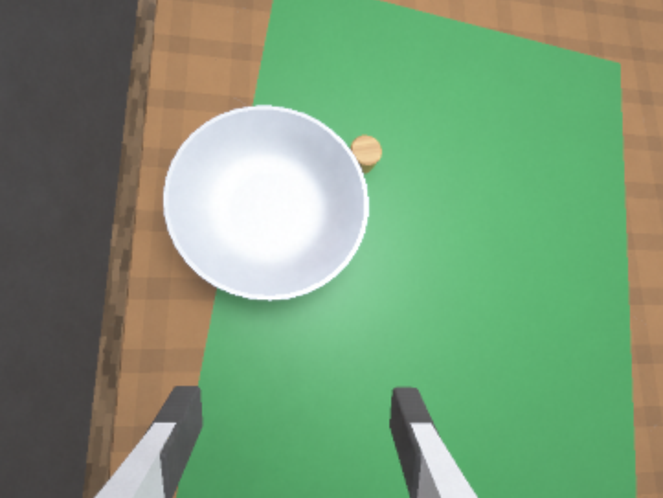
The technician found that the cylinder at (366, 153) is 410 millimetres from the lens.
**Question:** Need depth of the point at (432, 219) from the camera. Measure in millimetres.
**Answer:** Approx. 441 millimetres

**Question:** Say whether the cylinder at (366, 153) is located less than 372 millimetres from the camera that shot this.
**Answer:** Nope

